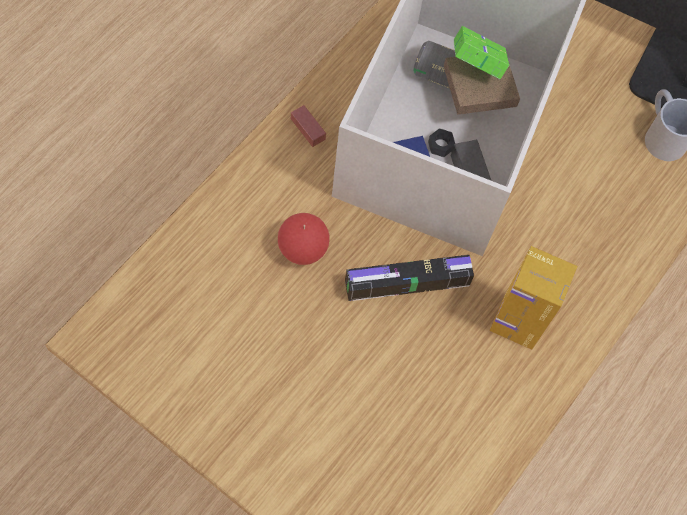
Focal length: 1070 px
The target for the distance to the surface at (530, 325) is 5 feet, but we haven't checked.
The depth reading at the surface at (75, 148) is 8.7 feet.
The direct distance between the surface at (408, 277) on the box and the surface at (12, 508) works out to 3.8 feet.
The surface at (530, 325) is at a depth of 5.2 feet.
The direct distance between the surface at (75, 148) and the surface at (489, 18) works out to 4.1 feet.
